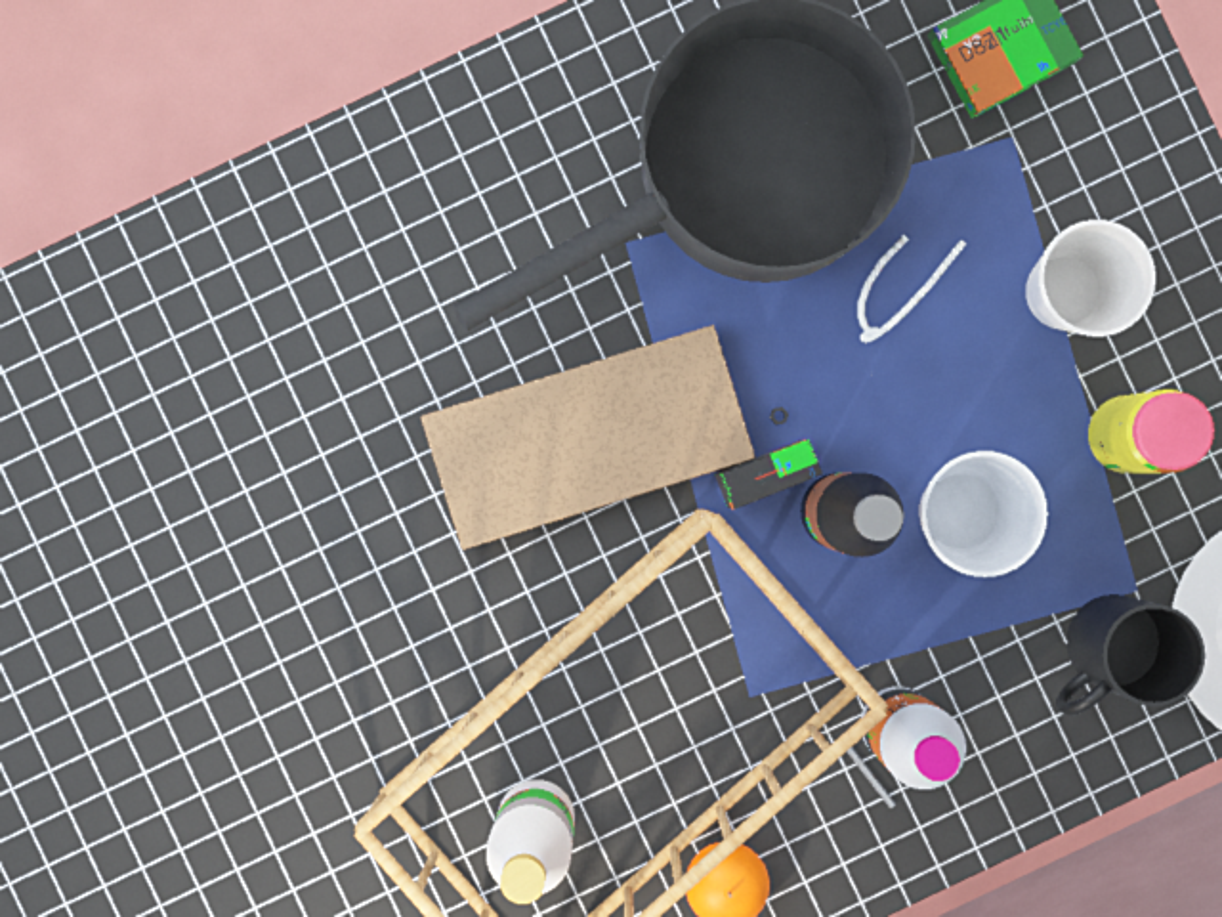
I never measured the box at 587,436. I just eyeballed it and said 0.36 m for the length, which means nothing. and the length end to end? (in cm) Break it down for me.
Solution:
Depth ~ 147.6 cm
Edge pixels: (441, 483), (734, 391)
Apparent size = sqrt((734 - 441)**2 + (483 - 391)**2) = 307 px
Focal length ~ 1930 px
True size = depth * apparent size / focal length = 147.6 * 307 / 1930 = 23.5 cm
